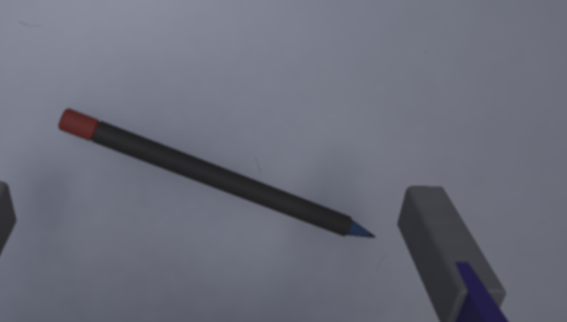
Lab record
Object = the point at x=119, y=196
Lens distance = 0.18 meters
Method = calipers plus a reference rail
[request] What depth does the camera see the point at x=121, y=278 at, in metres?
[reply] 0.185 m
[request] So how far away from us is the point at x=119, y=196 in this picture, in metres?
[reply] 0.18 m
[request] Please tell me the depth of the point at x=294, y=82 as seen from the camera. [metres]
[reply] 0.189 m
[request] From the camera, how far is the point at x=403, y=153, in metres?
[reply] 0.204 m
